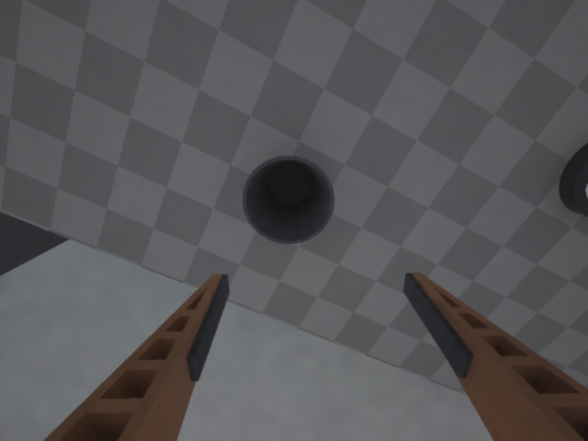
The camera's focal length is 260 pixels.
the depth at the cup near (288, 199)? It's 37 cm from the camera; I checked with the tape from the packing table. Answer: 37 cm
